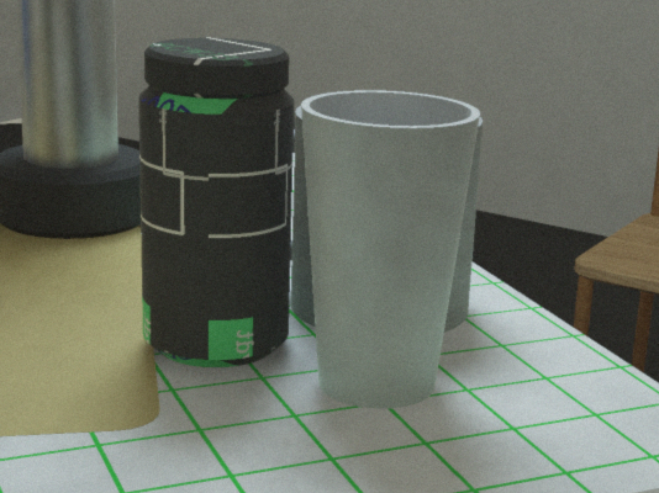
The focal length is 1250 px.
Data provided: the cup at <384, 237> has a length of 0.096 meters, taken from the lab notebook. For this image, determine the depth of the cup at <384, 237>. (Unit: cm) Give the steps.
True size = 9.6 cm (given)
Edge pixels: (389, 92), (402, 406)
Apparent size = sqrt((402 - 389)**2 + (406 - 92)**2) = 314 px
Distance = focal length * true size / apparent size = 1250 * 9.6 / 314 = 38.2 cm
